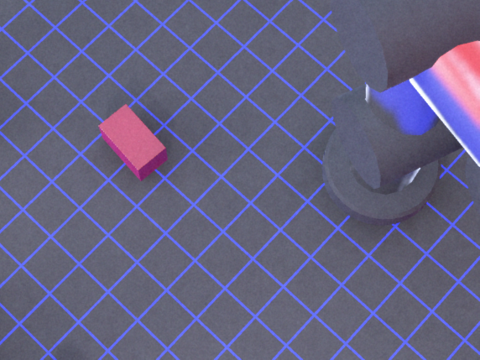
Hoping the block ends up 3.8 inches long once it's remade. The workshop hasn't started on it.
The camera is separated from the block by 44.2 inches.
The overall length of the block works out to 3.1 inches.
